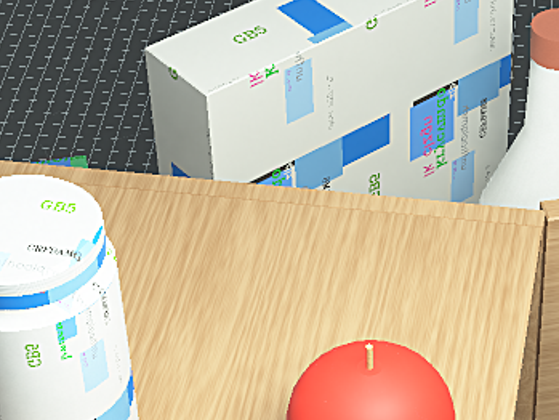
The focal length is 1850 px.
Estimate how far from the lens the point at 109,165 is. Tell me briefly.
The depth is 134.2 centimetres.

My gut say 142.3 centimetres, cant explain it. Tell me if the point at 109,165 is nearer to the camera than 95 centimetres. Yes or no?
No

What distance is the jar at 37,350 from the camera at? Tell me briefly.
It's about 62.9 centimetres away.

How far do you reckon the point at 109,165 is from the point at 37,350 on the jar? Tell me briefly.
About 71.9 centimetres apart.

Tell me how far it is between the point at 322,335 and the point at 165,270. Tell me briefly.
About 8.1 centimetres.

